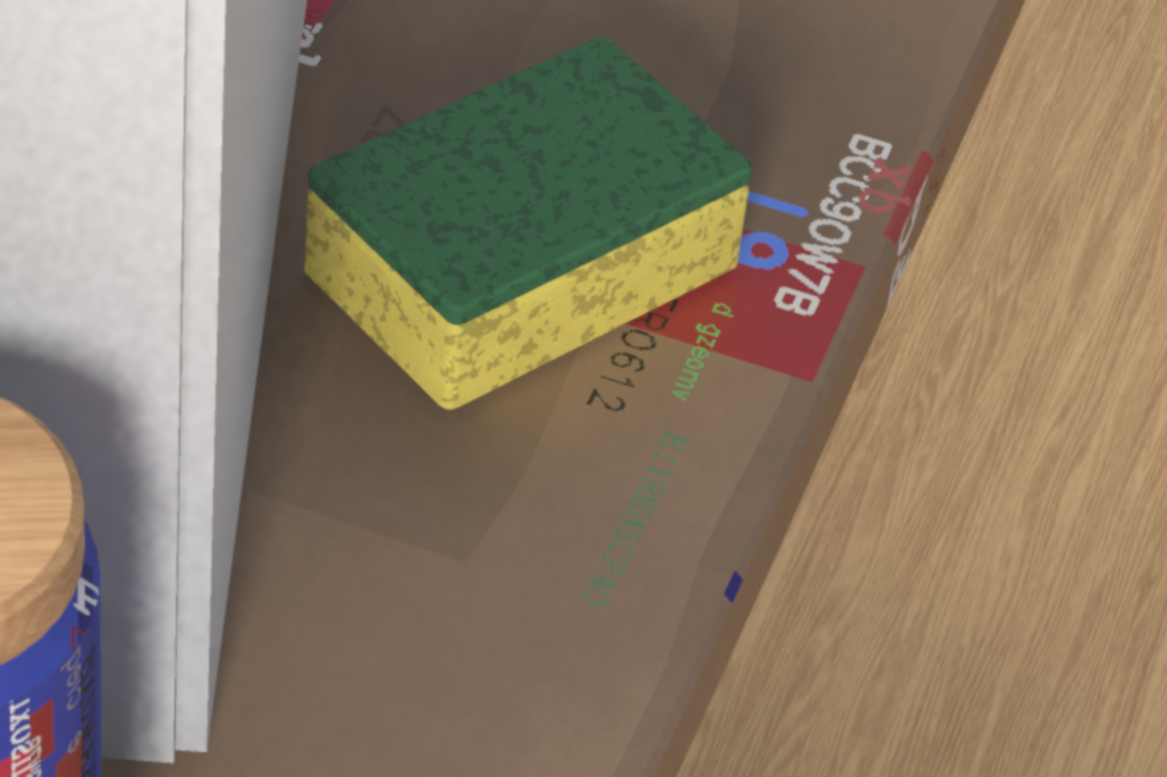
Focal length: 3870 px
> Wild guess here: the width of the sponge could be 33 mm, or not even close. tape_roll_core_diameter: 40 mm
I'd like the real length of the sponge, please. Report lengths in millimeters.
95 mm.
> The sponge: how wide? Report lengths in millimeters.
Probably around 64 mm.
